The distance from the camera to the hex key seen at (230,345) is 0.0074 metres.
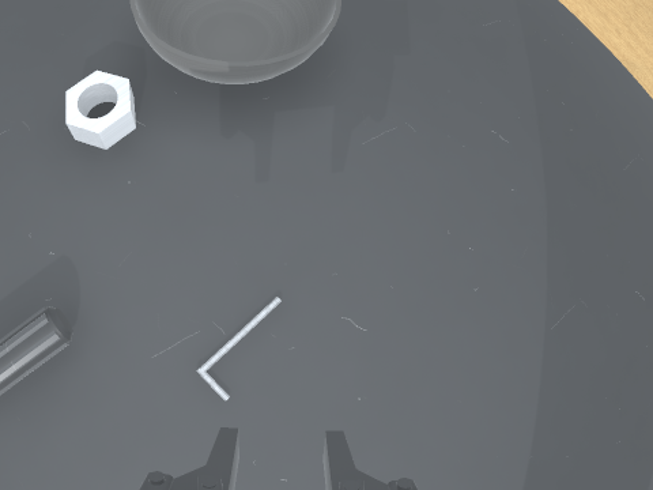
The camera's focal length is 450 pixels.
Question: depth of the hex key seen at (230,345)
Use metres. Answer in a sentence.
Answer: I think there's been a mix-up: it looks like 0.222 metres, not 0.0074 metres.

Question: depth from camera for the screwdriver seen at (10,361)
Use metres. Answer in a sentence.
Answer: That's 0.175 metres.

